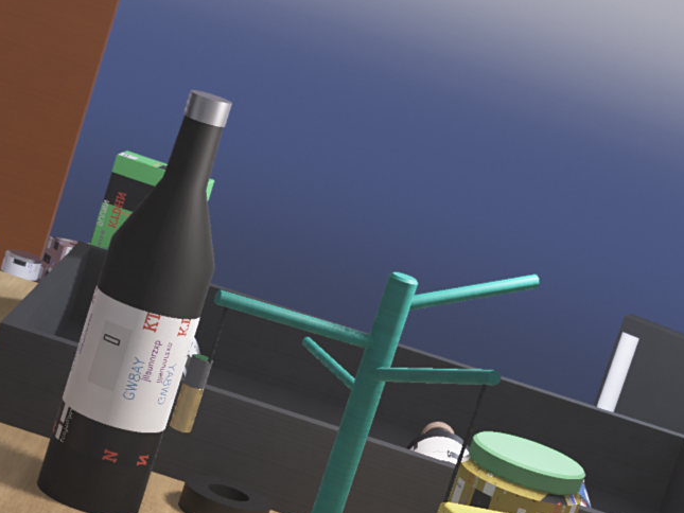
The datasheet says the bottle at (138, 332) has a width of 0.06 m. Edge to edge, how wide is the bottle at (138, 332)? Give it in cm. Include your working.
Real span ≈ 6.0 cm (given)
There's nothing to calculate: the width is 6.0 cm.
